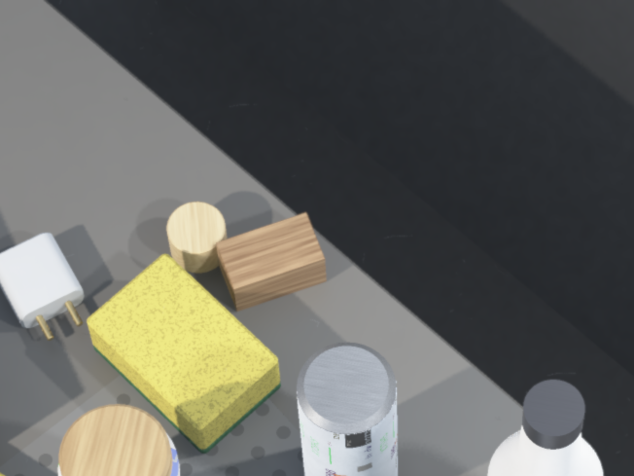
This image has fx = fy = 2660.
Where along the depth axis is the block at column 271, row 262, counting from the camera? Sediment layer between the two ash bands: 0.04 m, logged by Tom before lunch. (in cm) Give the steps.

Real size ≈ 5.9 cm
Opposite edges: (224, 277), (319, 246)
Size in the image = √((319 − 224)² + (277 − 246)²) = 100 px
Depth = focal length × real size / size in the image = 2660 × 5.9 / 100 = 156.9 cm
